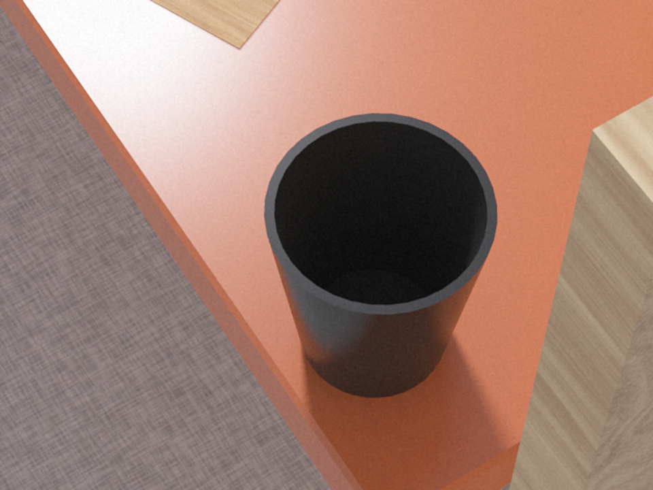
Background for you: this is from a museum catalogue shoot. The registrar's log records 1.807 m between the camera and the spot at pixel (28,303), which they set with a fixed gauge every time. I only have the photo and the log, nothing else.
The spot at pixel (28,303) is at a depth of 1.807 m.
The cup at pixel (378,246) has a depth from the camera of 0.826 m.
